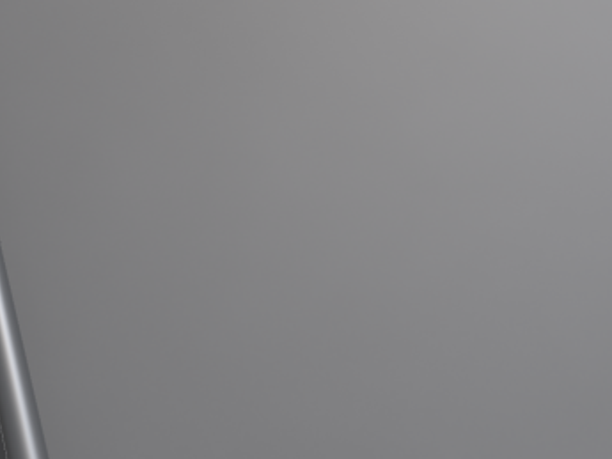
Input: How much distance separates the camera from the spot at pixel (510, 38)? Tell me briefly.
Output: The depth is 20.3 cm.
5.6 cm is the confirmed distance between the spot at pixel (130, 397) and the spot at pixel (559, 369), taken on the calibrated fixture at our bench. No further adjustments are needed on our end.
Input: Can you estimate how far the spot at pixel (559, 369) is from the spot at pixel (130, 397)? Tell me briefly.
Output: It comes to 5.6 cm.
